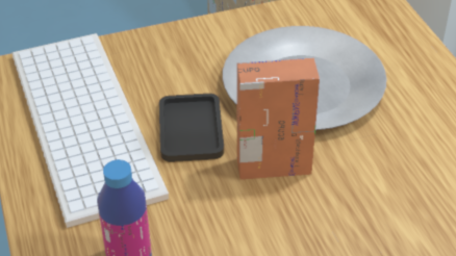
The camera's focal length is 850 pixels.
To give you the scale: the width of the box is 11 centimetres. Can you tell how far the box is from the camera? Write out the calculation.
True size = 11.0 cm (given)
Endpoints: (236, 119), (315, 119)
Apparent size = 315 − 236 = 79 px
Depth = focal length × true size / apparent size = 850 × 11.0 / 79 = 118.4 cm
